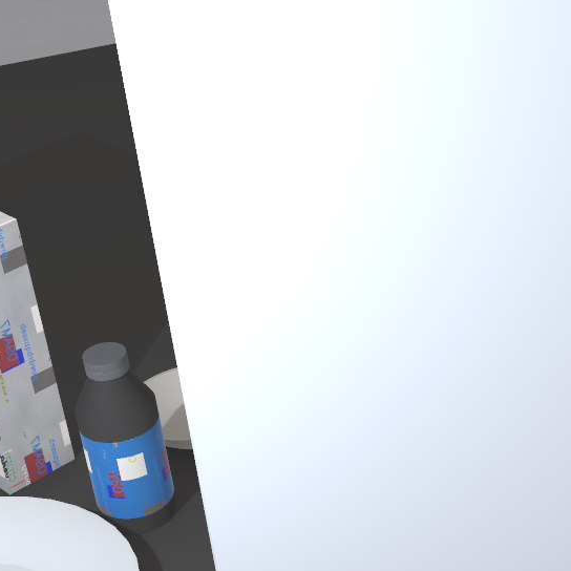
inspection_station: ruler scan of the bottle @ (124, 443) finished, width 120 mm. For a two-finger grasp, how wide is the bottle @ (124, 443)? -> 120 mm
